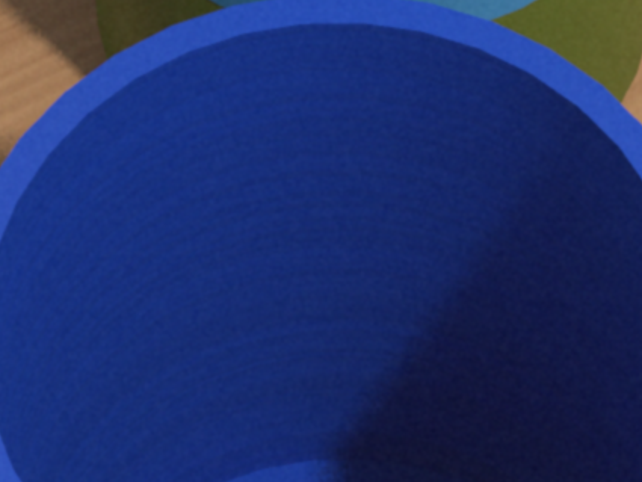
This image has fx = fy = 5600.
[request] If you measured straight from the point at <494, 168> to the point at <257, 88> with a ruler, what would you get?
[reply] Measured in 3D, the distance from the point at <494, 168> to the point at <257, 88> is 0.9in.
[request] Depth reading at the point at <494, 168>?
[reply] Relative to the camera, the point at <494, 168> sits at a depth of 20.1in.
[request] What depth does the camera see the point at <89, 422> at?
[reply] Along the camera's viewing axis, the point at <89, 422> is 21.1in out.
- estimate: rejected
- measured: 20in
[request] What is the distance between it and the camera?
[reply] The range from the camera to the point at <89, 422> is 20in.
